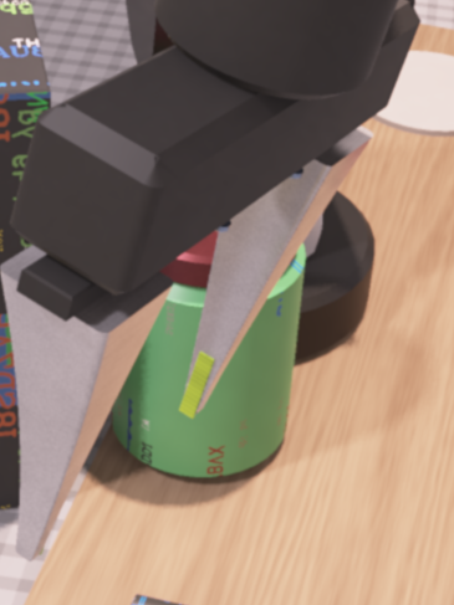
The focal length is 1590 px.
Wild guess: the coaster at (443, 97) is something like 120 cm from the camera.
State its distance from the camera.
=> Close to 91.7 cm.
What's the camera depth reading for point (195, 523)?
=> I'd say 64.1 cm.
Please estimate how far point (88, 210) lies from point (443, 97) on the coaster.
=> approx 64.8 cm
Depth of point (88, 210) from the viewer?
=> Estimated at 29.5 cm.
